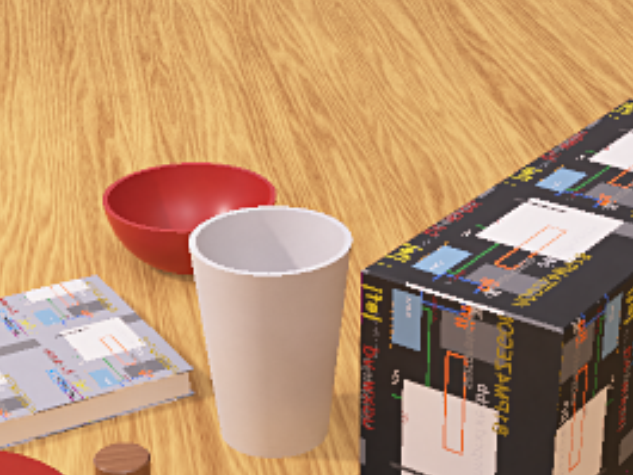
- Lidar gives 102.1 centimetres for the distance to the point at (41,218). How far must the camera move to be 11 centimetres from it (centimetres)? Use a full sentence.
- That would be 91.1 centimetres.
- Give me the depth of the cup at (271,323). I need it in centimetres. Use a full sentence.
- The cup at (271,323) has a depth from the camera of 73.4 centimetres.
